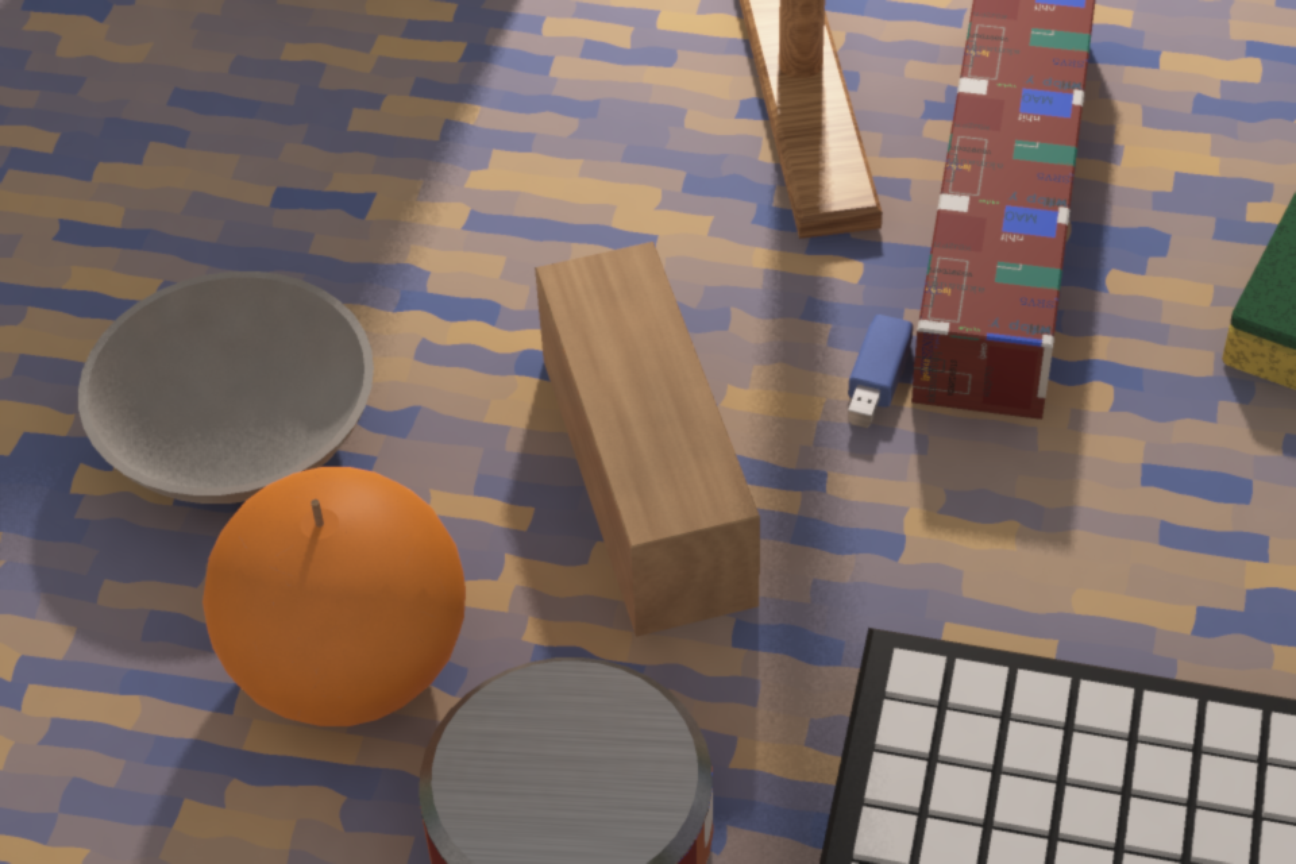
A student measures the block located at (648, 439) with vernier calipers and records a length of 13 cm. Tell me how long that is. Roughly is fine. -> 13 cm
